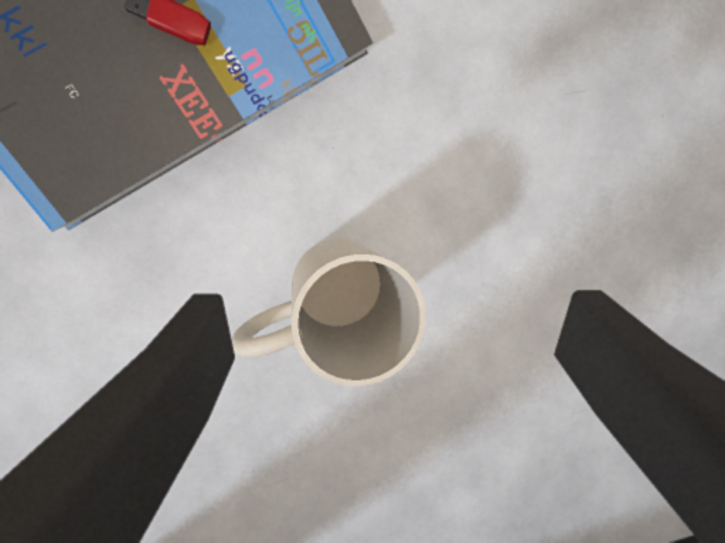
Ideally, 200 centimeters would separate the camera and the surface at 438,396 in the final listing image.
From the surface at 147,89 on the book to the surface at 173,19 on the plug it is 4 centimeters.
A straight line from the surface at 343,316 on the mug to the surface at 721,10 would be 37.2 centimeters long.
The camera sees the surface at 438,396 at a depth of 30 centimeters.
